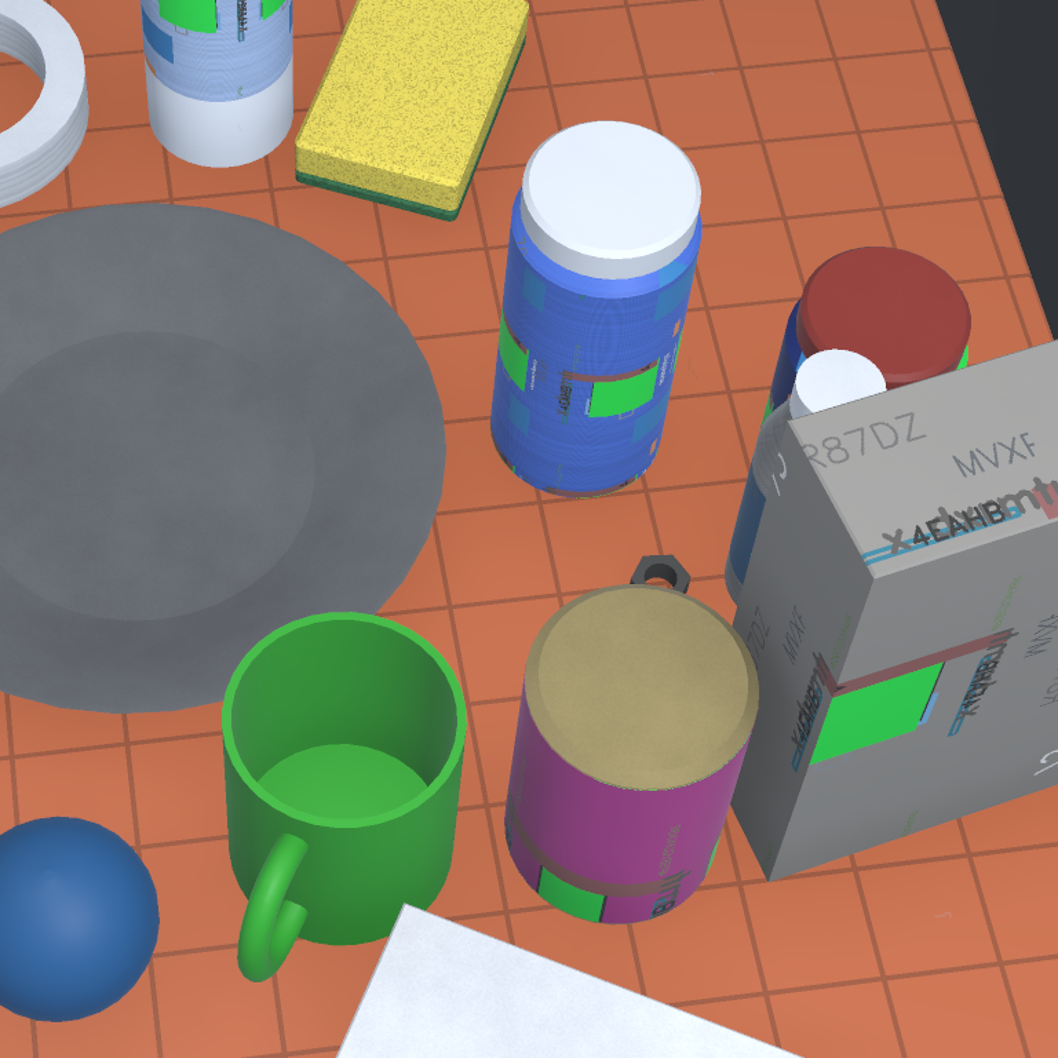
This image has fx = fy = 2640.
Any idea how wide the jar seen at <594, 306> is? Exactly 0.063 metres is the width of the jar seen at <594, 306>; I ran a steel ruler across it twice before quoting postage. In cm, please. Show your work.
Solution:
Real span: about 6.3 cm (from the question)
No estimate is needed, so the answer is 6.3 cm.
